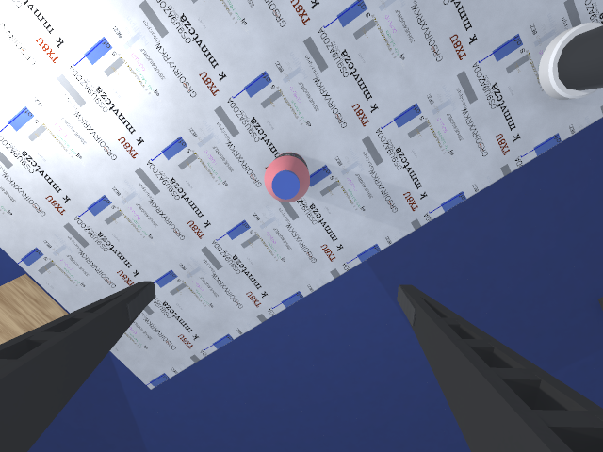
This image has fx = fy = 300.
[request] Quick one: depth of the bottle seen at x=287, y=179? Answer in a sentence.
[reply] It's about 31.4 centimetres away.
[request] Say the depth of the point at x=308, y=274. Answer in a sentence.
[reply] I'd say 49.7 centimetres.
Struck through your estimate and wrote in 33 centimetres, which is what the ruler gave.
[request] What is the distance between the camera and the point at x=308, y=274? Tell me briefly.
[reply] 33 centimetres from the camera.
